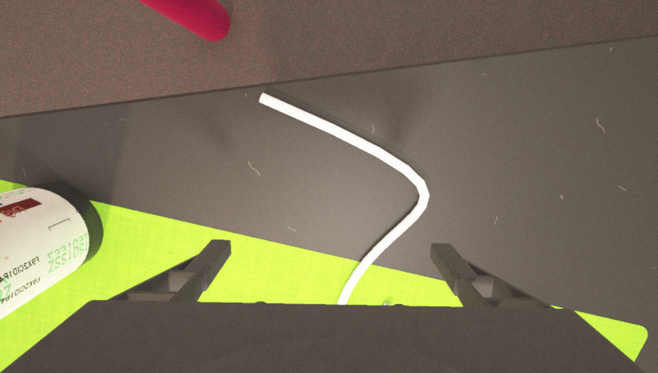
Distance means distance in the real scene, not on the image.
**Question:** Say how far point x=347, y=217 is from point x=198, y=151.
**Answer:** 11.2 centimeters.

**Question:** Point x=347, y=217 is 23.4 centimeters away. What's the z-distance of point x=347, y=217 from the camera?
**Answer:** 23.4 centimeters.

